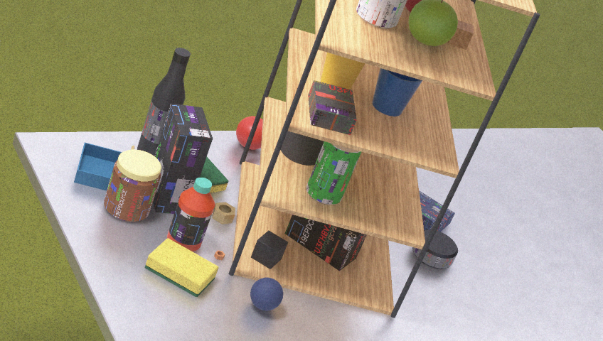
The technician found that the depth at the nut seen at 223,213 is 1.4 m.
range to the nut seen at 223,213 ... 1.4 m
